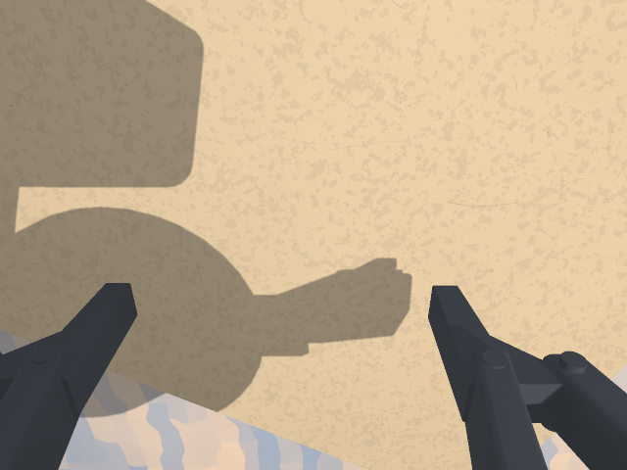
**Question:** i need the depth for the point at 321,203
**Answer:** 13.1 cm

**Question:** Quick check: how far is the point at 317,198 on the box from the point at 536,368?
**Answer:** 7 cm

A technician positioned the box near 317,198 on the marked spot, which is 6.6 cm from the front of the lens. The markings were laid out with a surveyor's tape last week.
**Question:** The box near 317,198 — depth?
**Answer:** 6.6 cm

